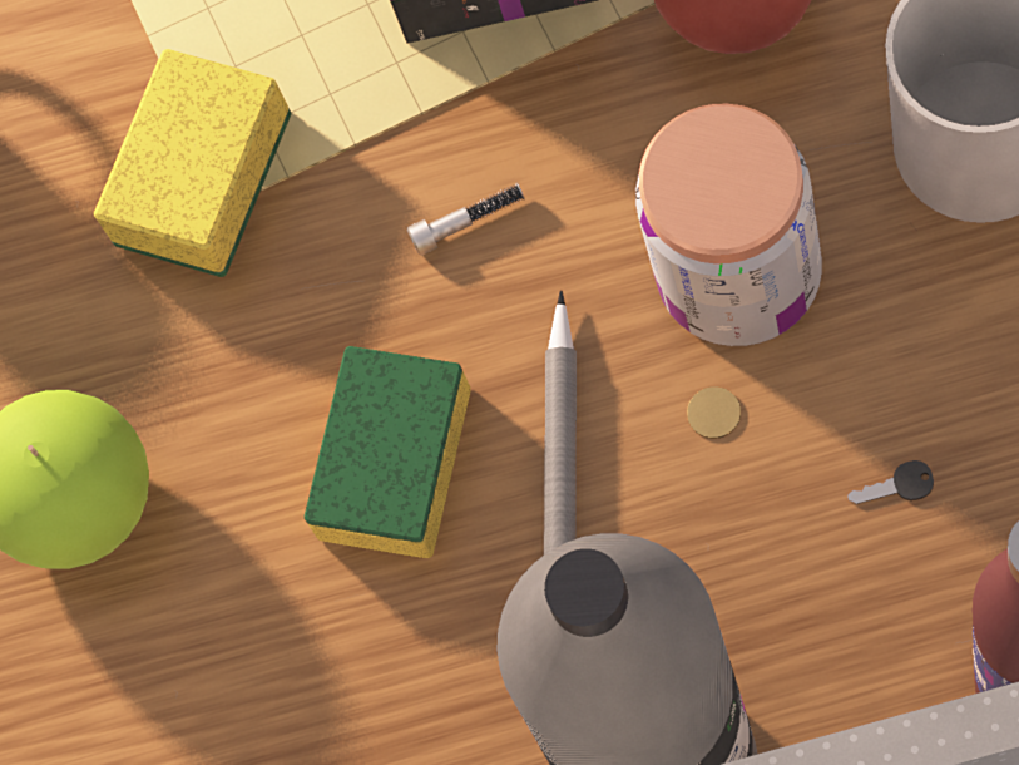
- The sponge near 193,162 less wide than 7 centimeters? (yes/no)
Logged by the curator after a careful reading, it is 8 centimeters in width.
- No.
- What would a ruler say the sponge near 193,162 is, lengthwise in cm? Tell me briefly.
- The span of the sponge near 193,162 along its longest direction is 12 centimeters.
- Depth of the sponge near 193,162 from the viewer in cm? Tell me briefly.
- The distance between the lens and the sponge near 193,162 is 185 centimeters.
